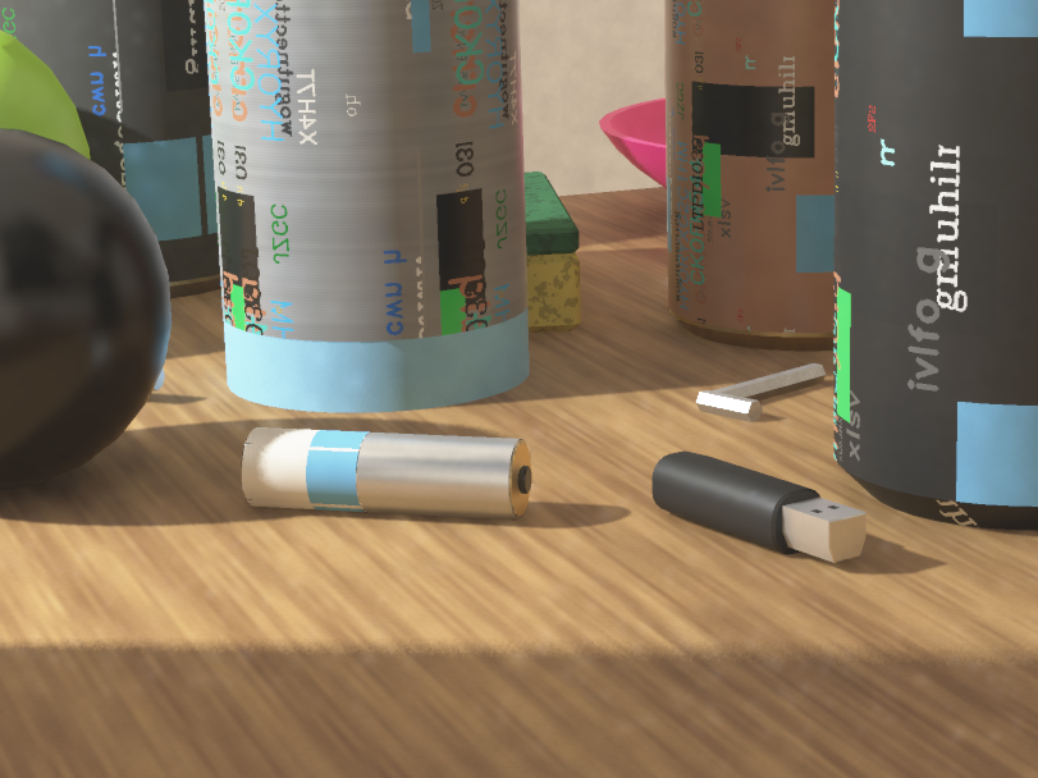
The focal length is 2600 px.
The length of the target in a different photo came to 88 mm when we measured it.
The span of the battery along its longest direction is 52 mm.
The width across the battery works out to 14 mm.
